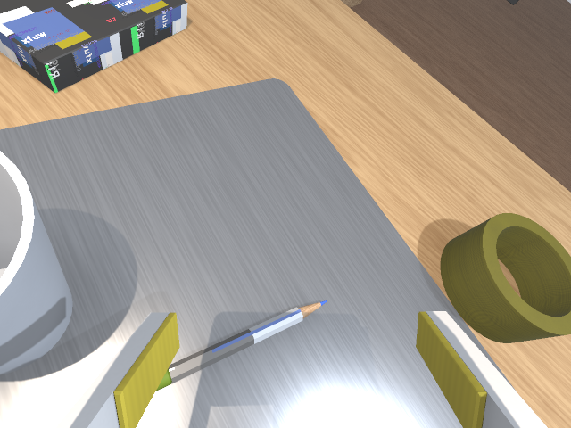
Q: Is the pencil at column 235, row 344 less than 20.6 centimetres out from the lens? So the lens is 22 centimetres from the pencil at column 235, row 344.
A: no
